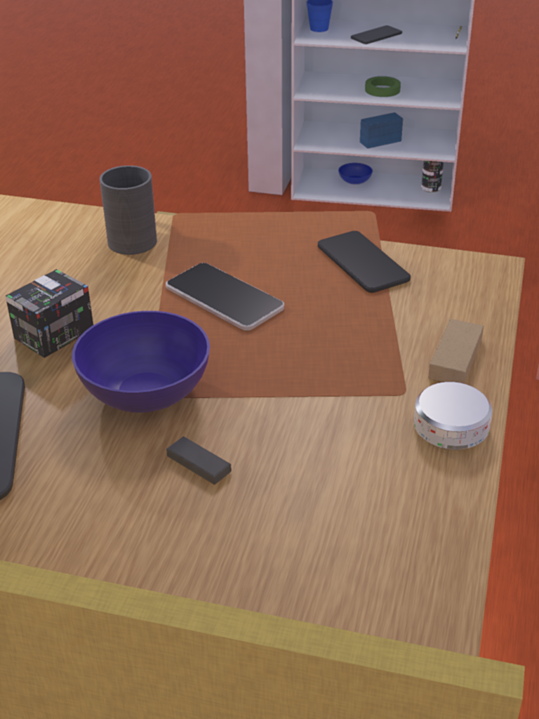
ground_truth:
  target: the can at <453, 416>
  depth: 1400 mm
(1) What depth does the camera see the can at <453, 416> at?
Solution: 1400 mm
